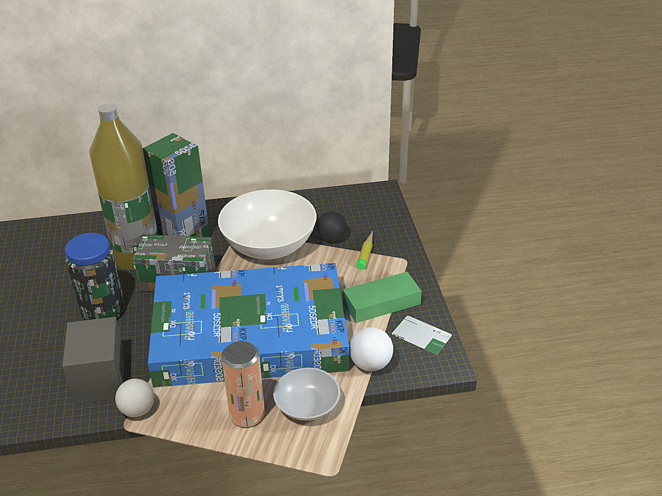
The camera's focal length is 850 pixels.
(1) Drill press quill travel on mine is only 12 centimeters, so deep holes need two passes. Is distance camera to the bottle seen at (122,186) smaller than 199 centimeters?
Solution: yes
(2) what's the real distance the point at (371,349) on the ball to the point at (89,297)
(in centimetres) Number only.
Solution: 47
